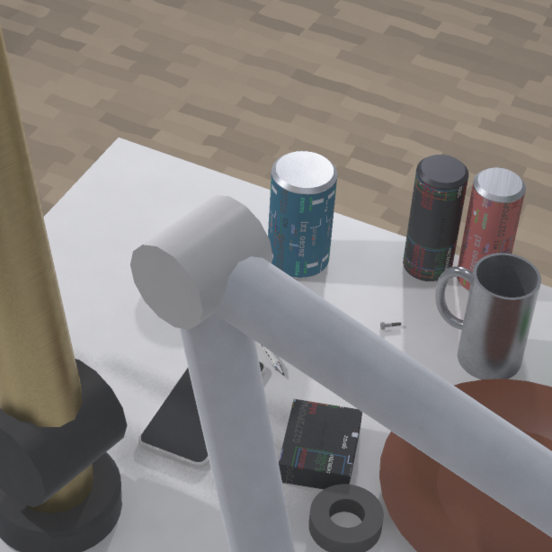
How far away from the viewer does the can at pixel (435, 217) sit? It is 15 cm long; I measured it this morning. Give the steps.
Actual size ≈ 15.0 cm (given)
Edges: (424, 281), (445, 155)
Size in pixels = √((445 - 424)² + (281 - 155)²) = 128 px
Focal length ≈ 1450 px
Depth = focal length × actual size / size in pixels = 1450 × 15.0 / 128 = 169.9 cm
